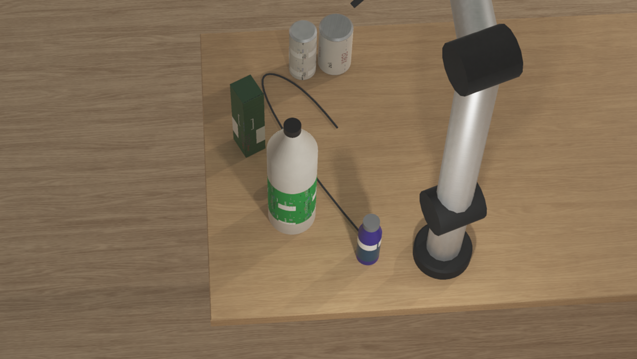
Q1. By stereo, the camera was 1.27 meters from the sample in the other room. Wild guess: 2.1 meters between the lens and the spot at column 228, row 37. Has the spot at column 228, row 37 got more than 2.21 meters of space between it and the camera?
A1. Yep.

